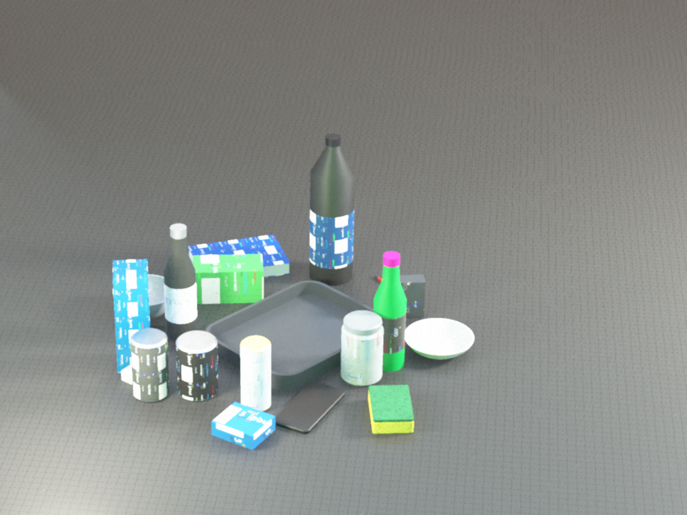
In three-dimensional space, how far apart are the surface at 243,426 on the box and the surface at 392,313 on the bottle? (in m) 0.36m.
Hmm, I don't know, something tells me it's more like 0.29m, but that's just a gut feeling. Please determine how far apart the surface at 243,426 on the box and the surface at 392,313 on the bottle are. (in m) 0.36m.
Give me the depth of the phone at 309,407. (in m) 3.23m.
